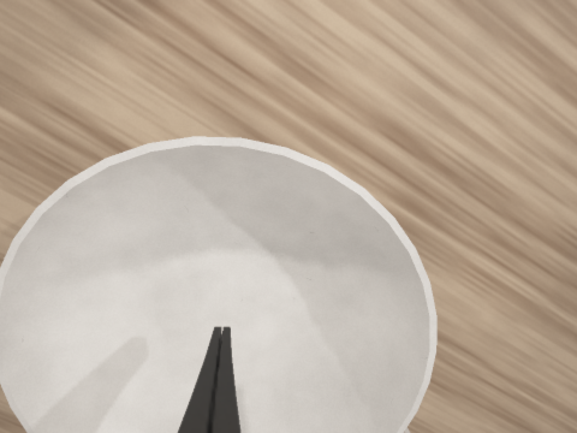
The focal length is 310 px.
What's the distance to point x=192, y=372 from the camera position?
181mm

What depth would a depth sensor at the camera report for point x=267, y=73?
149mm

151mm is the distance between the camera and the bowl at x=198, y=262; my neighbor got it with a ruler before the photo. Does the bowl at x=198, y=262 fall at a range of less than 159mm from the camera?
yes

